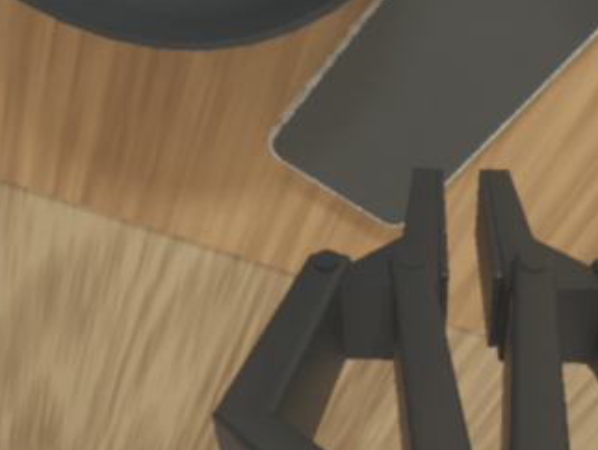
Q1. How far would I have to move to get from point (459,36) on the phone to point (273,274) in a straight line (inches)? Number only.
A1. 6

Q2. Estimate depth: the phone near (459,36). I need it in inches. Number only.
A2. 8.6

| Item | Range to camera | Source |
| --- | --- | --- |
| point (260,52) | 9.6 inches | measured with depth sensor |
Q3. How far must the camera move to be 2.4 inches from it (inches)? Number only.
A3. 7.2

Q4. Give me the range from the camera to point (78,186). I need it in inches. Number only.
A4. 11.8

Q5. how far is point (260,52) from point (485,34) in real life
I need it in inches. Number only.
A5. 3.4

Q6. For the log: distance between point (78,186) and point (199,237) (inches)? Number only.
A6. 2.2

